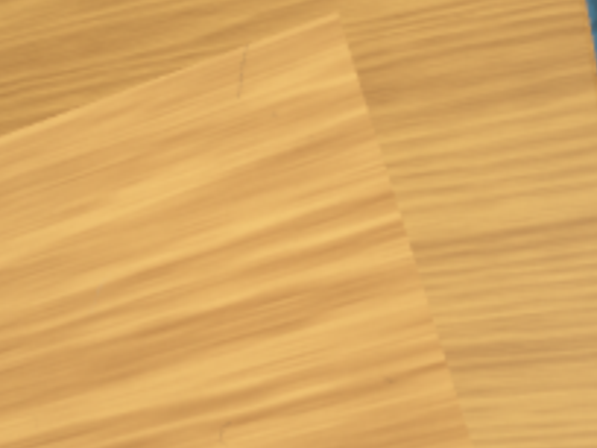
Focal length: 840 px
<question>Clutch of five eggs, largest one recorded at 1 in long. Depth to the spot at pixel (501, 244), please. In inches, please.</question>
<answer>9 in.</answer>
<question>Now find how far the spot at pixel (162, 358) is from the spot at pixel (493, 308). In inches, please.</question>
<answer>3.5 in.</answer>
